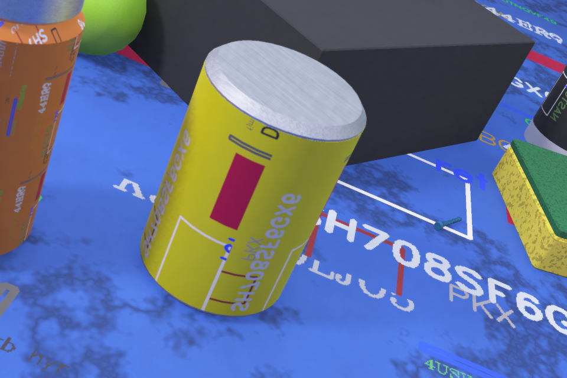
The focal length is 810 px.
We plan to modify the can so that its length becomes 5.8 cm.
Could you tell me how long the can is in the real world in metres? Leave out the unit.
0.126
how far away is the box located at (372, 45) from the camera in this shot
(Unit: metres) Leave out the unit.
0.469
